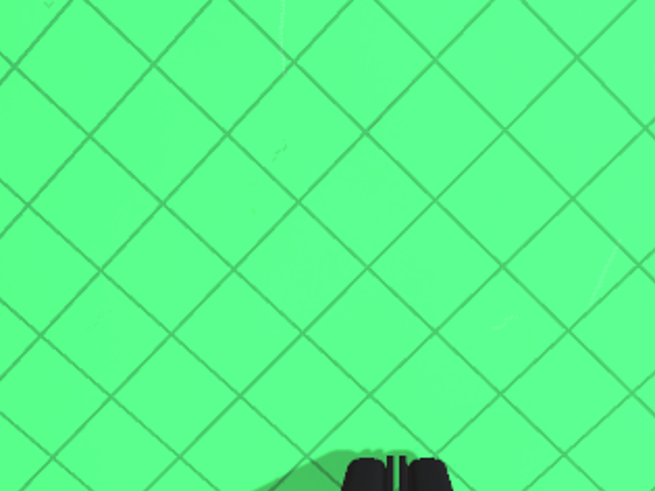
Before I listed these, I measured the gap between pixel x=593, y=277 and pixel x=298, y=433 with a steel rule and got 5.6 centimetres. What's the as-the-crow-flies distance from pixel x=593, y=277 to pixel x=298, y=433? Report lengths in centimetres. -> 5.6
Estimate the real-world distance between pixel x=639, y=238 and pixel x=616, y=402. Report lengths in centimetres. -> 2.8
